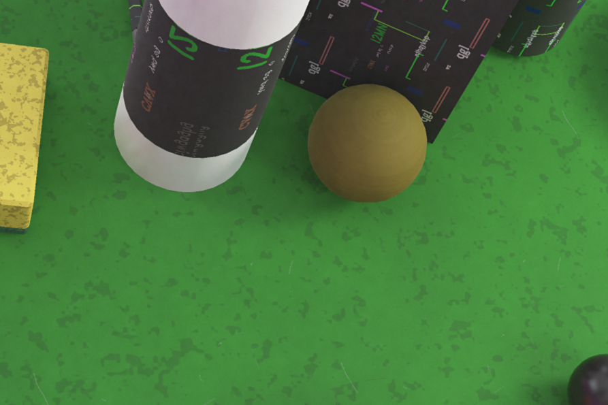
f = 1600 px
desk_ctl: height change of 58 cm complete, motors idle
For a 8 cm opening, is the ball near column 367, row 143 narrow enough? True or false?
true
